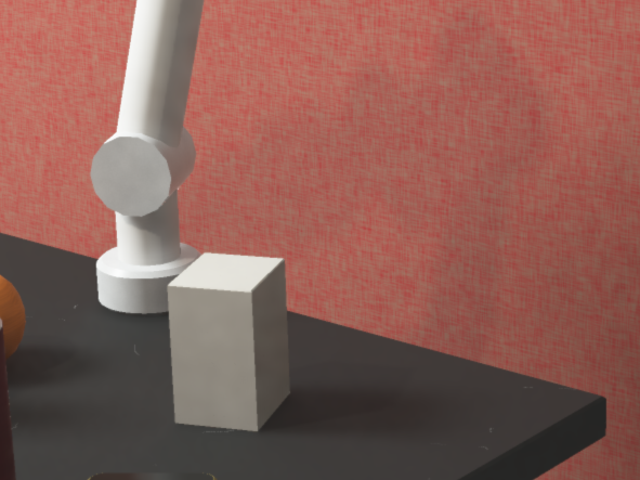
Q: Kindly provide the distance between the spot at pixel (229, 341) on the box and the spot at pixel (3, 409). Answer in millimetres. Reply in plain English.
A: 195 mm
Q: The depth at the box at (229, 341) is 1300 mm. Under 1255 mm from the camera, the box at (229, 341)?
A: no
